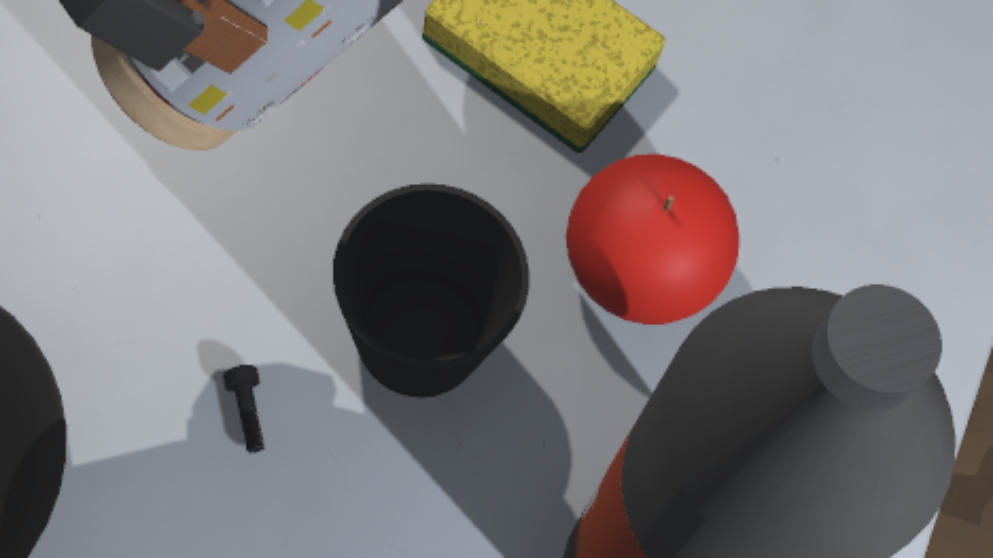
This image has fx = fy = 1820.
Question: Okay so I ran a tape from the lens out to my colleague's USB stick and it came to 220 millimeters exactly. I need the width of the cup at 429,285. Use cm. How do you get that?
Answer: Distance ≈ 73.5 cm
Edge pixels: (358, 348), (496, 210)
Size in pixels = √((496 − 358)² + (348 − 210)²) = 195 px
Real size = distance × size in pixels ÷ focal length = 73.5 × 195 ÷ 1820 = 7.9 cm
